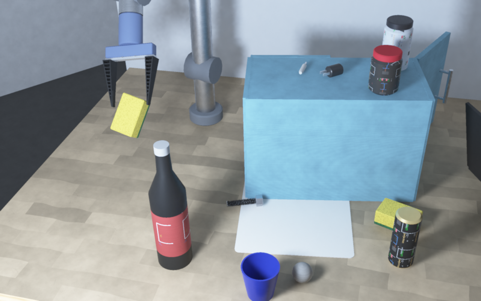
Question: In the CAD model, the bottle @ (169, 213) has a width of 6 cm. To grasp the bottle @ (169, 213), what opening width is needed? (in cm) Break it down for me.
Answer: Actual span = 6.0 cm (from the question)
So the width is 6.0 cm.
